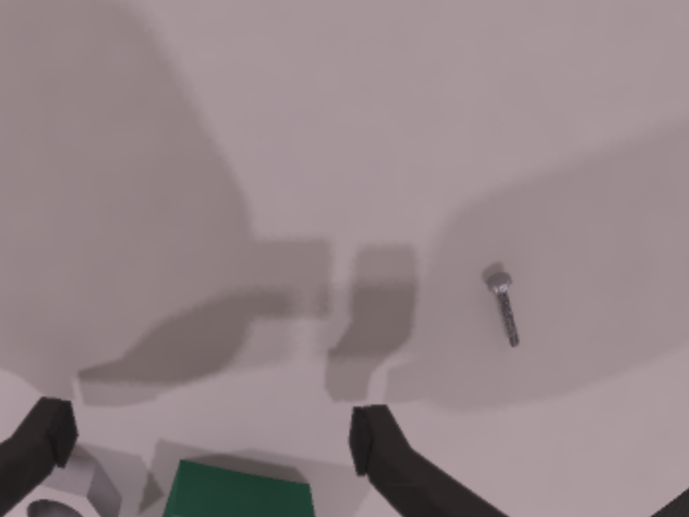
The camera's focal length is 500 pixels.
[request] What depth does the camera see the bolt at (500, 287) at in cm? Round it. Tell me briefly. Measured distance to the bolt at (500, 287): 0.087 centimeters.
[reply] It looks closer to 13 centimeters, so I'd double-check that 0.087 centimeters.
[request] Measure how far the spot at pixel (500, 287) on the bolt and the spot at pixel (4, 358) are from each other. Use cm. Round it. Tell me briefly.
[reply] It's about 14 centimeters.
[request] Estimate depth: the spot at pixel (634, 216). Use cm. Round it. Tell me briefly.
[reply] Looks like 14 centimeters.
